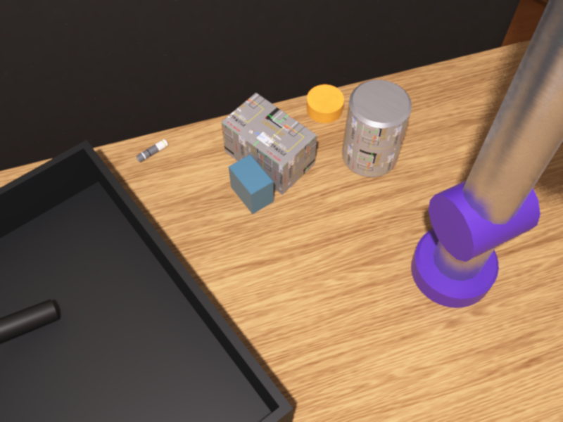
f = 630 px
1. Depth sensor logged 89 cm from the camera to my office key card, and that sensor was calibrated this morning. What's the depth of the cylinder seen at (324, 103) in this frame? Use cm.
85.7
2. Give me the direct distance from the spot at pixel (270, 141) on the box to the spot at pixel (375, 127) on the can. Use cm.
12.9
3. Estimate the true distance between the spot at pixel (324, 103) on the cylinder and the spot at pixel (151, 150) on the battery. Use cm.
24
